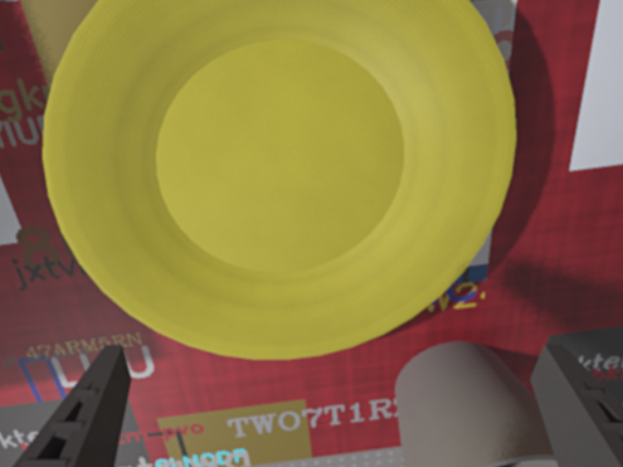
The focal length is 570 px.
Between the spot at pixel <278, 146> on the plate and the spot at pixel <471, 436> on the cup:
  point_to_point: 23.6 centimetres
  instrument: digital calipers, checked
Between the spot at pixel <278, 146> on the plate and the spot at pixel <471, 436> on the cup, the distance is 23.6 centimetres.
